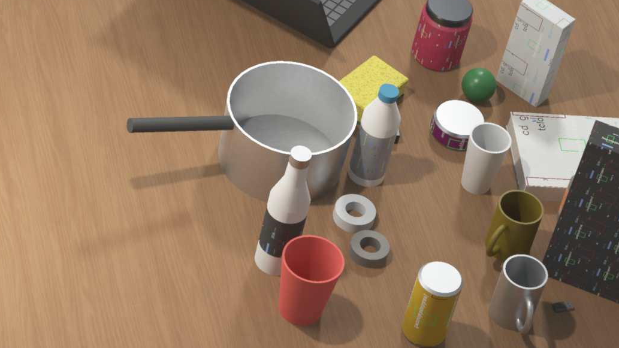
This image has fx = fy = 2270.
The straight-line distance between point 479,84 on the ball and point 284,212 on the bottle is 0.5 m.
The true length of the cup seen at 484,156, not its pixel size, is 0.1 m.
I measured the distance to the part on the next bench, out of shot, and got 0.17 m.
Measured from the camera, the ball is 3.6 m away.
